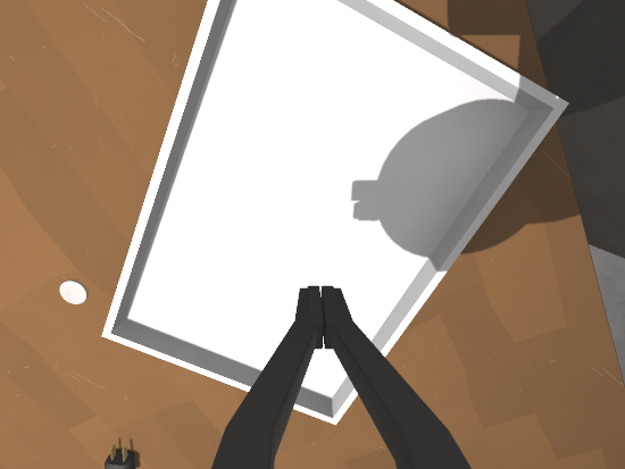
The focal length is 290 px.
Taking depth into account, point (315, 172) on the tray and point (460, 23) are 13.5cm apart.
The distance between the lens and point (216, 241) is 23.8cm.
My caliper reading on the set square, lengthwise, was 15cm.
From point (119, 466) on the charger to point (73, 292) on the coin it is 20.3cm.
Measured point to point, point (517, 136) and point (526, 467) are 36.2cm apart.
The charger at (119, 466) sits 30.5cm from the camera.
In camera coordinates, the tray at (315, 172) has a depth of 22.2cm.
